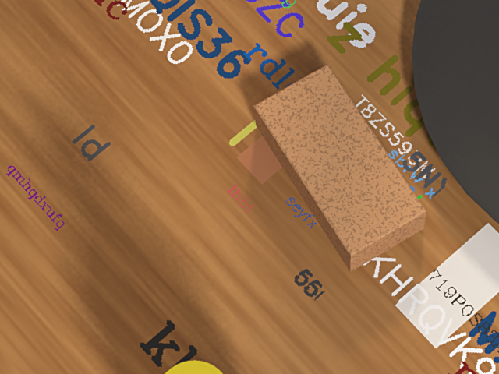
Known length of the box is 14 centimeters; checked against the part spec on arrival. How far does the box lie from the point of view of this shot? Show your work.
True size ≈ 14.0 cm (as stated)
Opposite edges: (288, 87), (391, 247)
Size in the image = √((391 - 288)² + (247 - 87)²) = 190 px
Focal length ≈ 1620 px
Depth = focal length × true size / size in the image = 1620 × 14.0 / 190 = 119.4 cm
